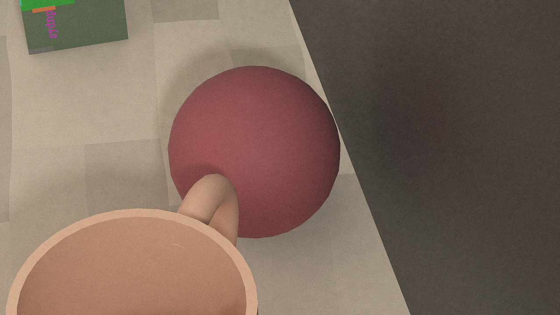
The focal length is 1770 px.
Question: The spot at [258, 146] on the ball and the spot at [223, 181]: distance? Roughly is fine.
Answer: about 3 cm

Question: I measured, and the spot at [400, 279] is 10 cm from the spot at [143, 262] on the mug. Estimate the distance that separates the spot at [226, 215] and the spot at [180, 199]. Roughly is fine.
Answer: about 7 cm

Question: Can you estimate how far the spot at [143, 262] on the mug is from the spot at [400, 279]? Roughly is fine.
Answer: 10 cm

